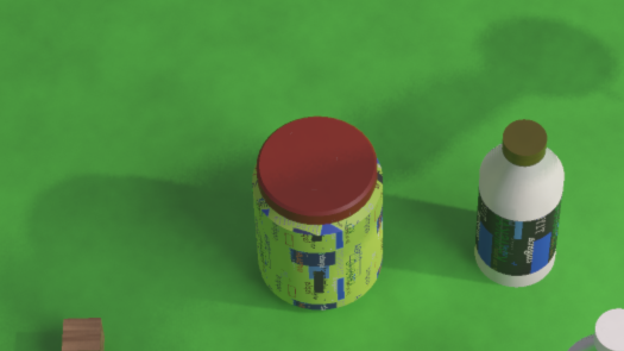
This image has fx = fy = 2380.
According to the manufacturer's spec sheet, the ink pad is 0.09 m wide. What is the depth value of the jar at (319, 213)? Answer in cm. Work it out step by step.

True size: about 8.6 cm
Edge pixels: (254, 213), (382, 213)
Size in pixels = 382 - 254 = 128 px
Depth = focal length * true size / size in pixels = 2380 * 8.6 / 128 = 159.9 cm
